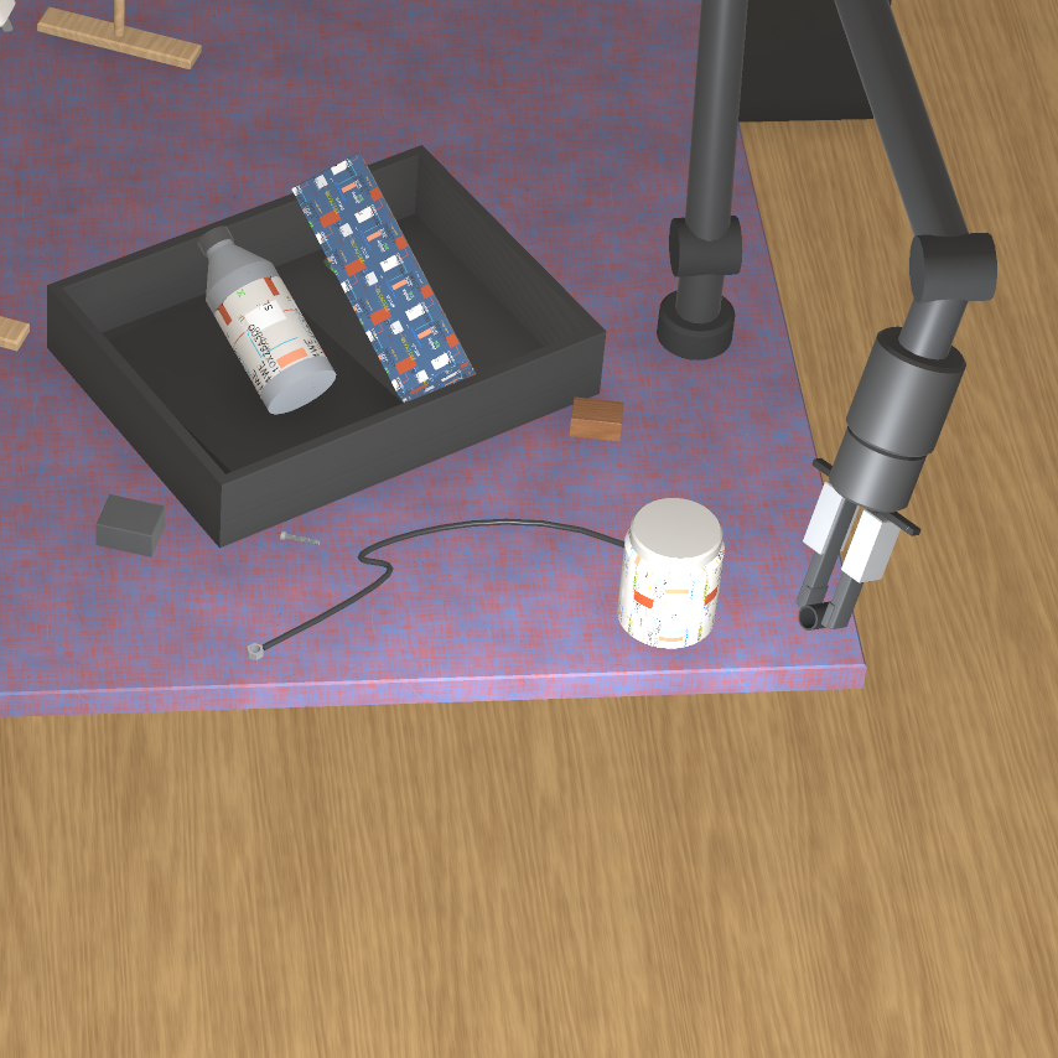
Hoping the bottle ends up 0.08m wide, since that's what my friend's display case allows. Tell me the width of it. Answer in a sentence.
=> I'd put it at 0.07m.
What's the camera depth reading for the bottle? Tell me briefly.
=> Looks like 4.08m.
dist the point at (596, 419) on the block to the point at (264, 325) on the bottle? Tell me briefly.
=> 0.31m
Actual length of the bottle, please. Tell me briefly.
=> 0.18m or so.
